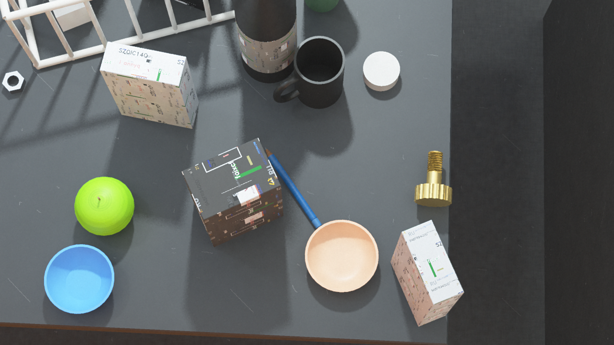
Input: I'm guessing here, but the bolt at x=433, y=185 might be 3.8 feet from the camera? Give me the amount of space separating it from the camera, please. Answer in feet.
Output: 4.9
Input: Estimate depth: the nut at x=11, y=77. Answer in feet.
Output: 5.1
